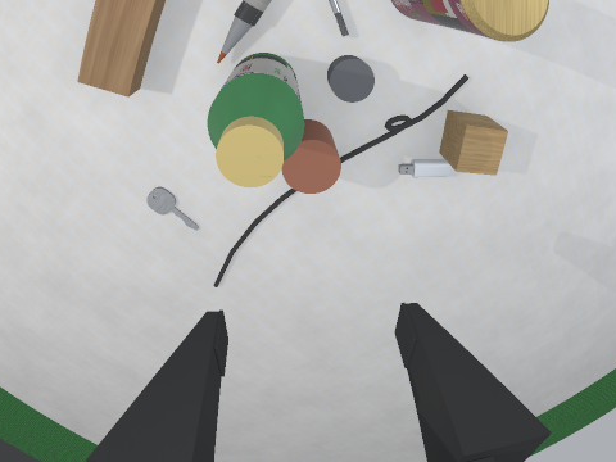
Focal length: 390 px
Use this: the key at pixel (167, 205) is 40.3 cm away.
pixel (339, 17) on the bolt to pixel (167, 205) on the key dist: 26.3 cm
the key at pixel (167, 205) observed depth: 40.3 cm
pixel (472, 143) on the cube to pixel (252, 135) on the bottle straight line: 23.6 cm
